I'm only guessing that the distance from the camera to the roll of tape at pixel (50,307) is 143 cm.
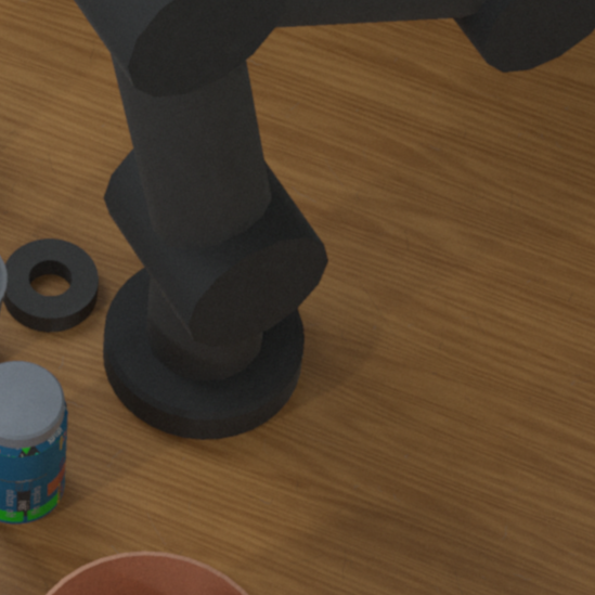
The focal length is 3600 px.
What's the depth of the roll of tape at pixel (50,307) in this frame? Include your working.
Actual size: about 6.7 cm
Edge pixels: (7, 284), (98, 287)
Size in the image = sqrt((98 - 7)^2 + (287 - 284)^2) = 91 px
Depth = focal length * actual size / size in the image = 3600 * 6.7 / 91 = 265.1 cm
